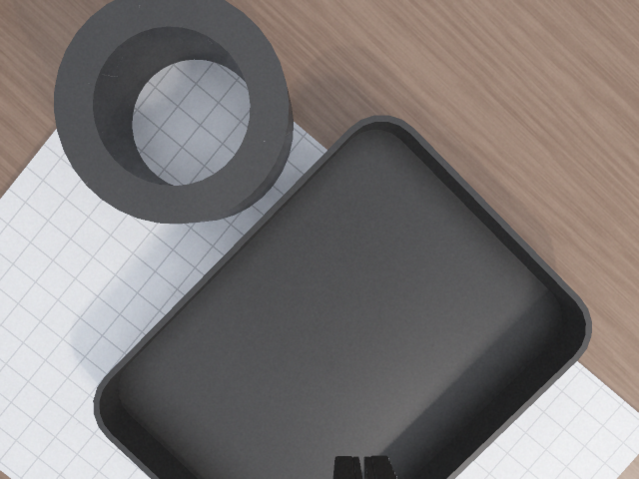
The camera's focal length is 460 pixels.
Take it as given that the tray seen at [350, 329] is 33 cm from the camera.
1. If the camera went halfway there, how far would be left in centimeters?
16.5 centimetres
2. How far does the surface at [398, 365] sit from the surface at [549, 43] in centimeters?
25.3 centimetres
